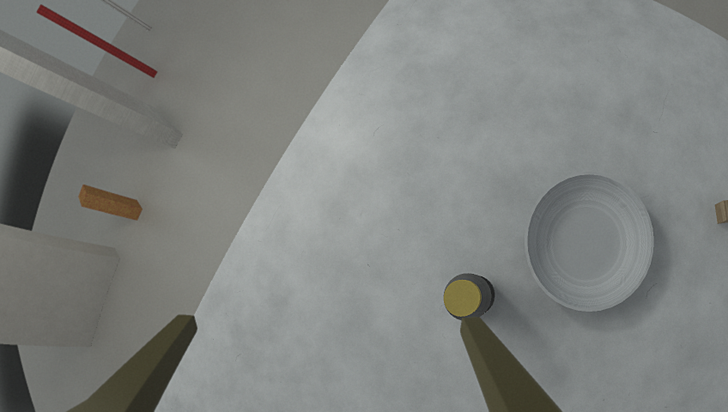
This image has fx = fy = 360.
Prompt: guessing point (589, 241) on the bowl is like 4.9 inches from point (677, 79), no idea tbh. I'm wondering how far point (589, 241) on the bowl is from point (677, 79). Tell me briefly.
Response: I'd say 9.7 inches.

